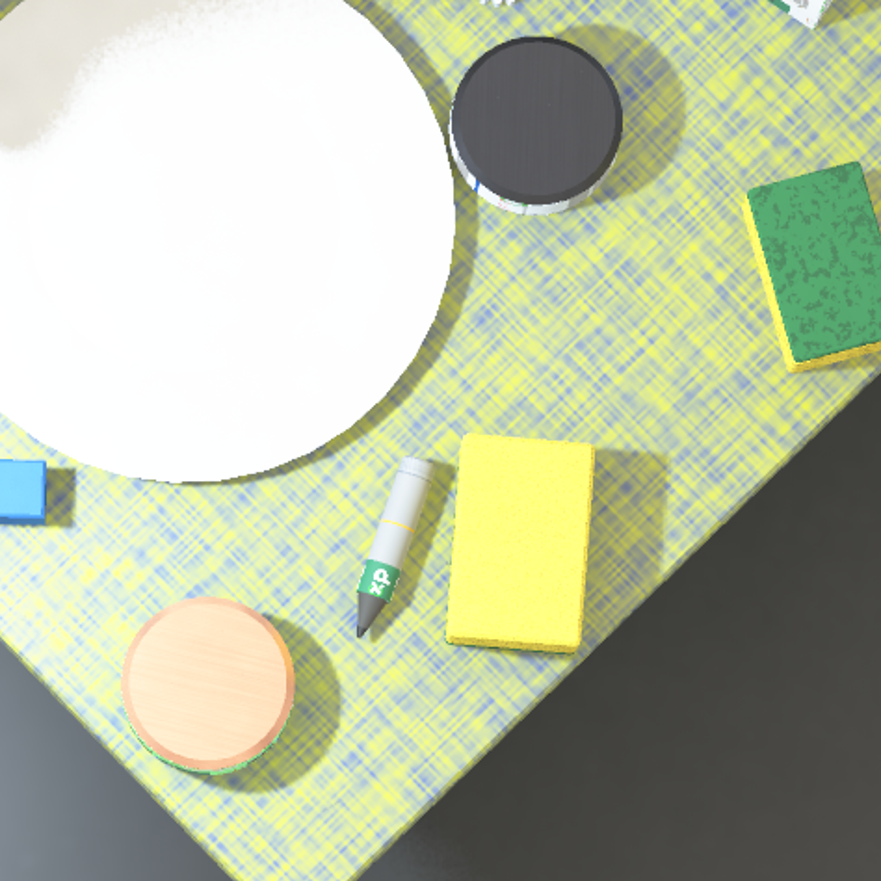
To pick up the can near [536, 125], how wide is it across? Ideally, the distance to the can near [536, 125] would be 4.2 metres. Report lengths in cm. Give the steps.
Depth ≈ 310.6 cm
Opposite edges: (450, 125), (621, 125)
Size in the image = 621 - 450 = 171 px
Focal length ≈ 6300 px
Real size = depth * size in the image / focal length = 310.6 * 171 / 6300 = 8.4 cm
